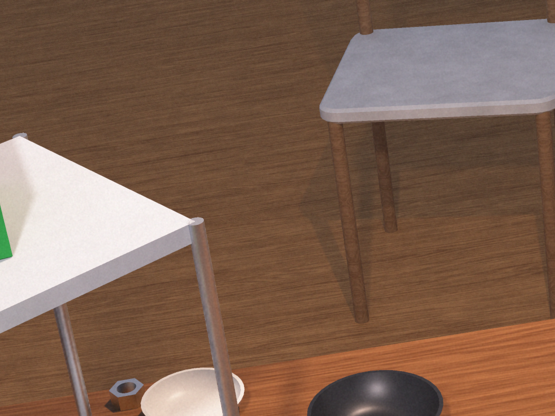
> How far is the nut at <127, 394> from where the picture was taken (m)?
about 1.28 metres
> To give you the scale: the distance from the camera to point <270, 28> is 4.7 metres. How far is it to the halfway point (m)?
2.35 metres
